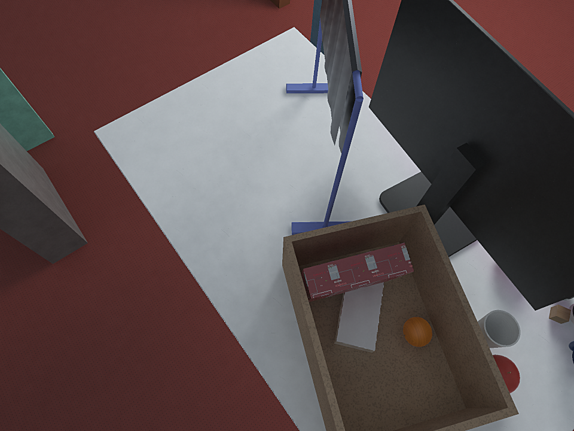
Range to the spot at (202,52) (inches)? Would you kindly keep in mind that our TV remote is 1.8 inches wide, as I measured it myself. 89.5
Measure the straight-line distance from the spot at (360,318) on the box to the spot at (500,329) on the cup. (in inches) 11.4
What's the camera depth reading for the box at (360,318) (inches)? 34.4
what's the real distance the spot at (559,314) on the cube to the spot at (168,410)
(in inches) 51
